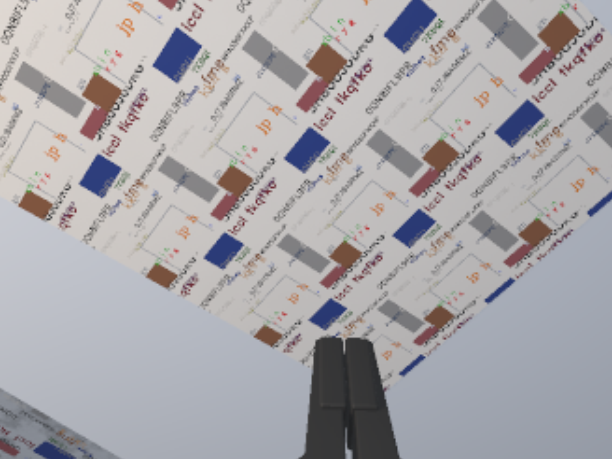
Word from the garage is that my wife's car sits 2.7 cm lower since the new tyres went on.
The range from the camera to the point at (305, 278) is 22.7 cm.
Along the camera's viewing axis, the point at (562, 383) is 27 cm out.
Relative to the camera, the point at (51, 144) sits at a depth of 18.8 cm.
